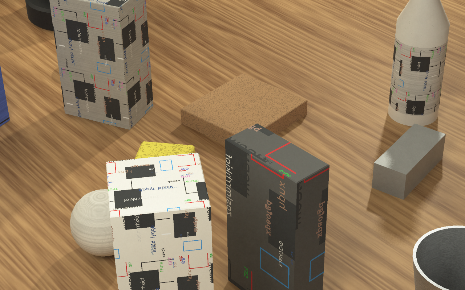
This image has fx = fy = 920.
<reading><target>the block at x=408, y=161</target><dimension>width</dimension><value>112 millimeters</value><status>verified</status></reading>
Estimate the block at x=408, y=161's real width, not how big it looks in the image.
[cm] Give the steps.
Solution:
Real size ≈ 11.2 cm (as stated)
There's nothing to calculate: the width is 11.2 cm.
